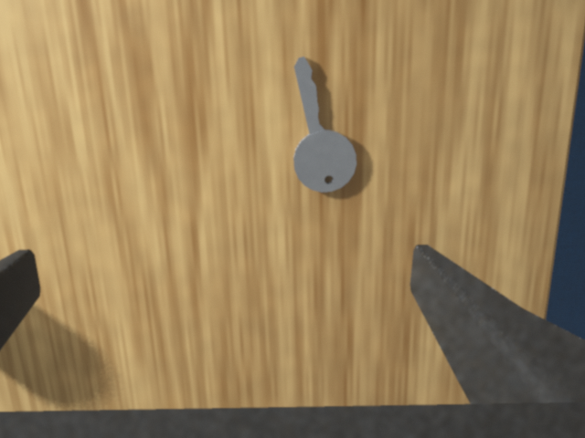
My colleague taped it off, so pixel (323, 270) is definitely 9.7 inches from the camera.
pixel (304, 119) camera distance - 8.8 inches.
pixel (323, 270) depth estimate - 9.7 inches.
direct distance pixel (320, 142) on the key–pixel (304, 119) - 0.5 inches.
